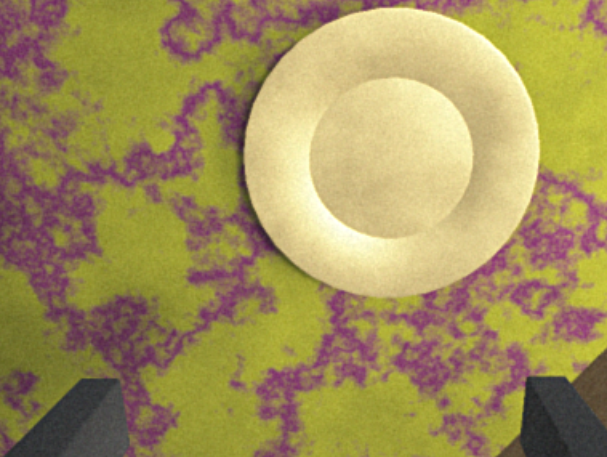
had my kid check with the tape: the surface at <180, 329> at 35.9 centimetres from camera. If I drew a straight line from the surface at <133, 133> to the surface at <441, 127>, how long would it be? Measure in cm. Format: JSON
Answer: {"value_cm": 19.2}
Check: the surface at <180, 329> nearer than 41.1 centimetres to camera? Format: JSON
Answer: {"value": true}
